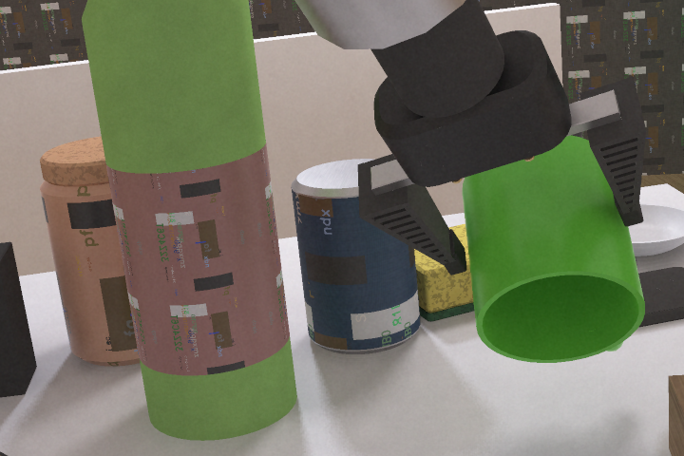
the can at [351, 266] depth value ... 0.697 meters
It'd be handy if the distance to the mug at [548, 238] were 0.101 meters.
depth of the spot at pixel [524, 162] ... 0.57 meters
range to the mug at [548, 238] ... 0.539 meters
